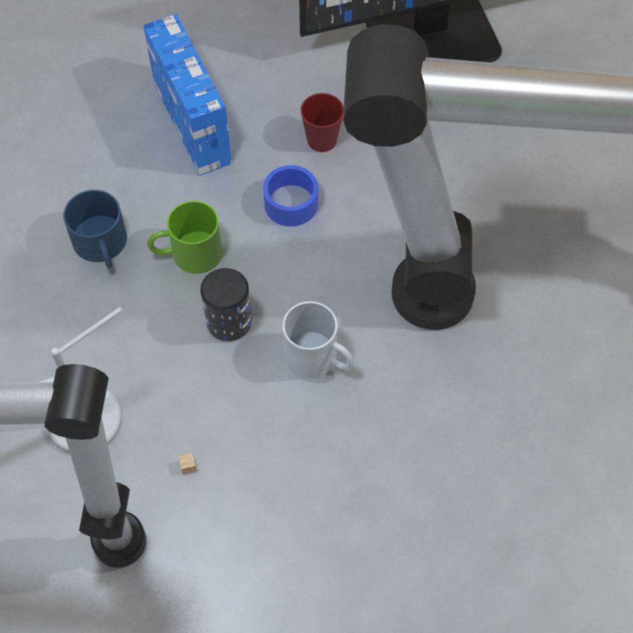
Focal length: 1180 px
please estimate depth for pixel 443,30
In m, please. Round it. 2.2 m.
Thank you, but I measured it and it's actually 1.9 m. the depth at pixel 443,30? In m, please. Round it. 1.9 m.
